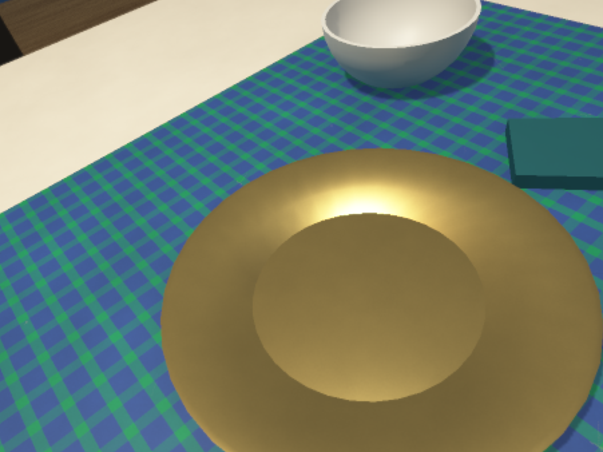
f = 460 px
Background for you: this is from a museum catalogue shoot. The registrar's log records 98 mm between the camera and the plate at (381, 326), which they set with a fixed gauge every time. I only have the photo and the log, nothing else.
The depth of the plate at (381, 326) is 98 mm.
